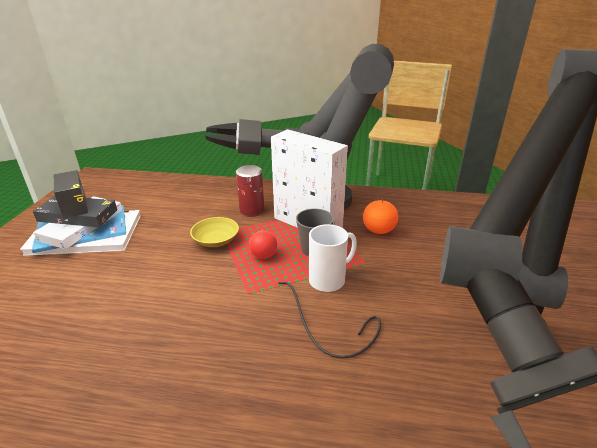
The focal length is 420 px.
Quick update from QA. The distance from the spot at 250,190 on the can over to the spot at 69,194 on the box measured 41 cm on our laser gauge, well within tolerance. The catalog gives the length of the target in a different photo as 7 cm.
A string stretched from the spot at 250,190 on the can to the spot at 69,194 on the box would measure 41 cm.
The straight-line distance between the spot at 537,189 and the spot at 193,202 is 89 cm.
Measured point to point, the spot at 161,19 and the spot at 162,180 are 288 cm apart.
